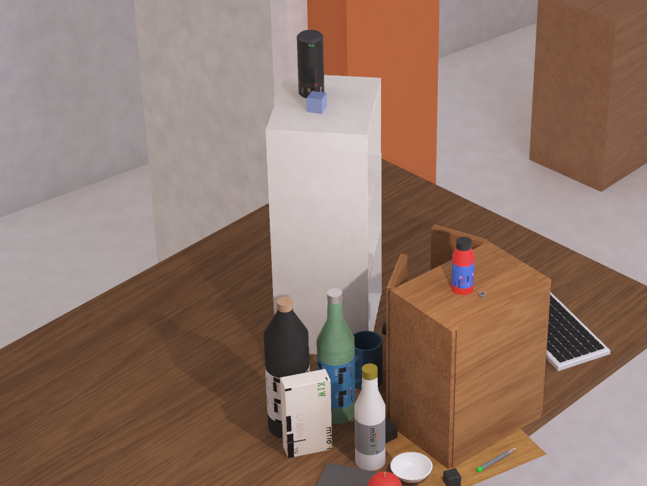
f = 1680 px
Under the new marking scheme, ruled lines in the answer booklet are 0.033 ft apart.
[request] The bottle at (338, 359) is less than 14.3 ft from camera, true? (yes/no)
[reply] yes
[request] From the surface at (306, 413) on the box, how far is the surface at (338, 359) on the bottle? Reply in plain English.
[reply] About 0.4 ft.
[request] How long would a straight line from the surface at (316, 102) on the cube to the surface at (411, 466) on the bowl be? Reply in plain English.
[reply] Looks like 2.4 ft.
